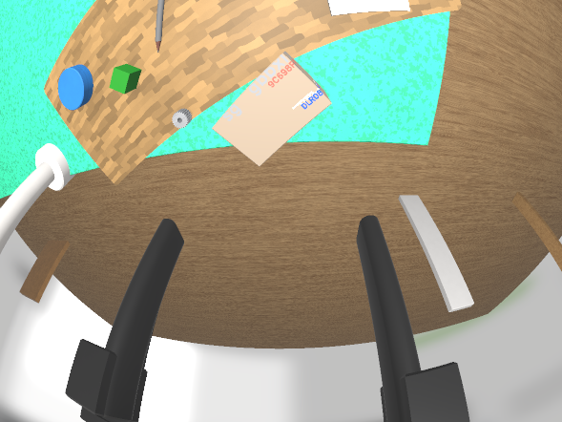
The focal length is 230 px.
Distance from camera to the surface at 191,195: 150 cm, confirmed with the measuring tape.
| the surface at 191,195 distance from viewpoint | 150 cm |
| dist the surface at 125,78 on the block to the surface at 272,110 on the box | 17.3 cm |
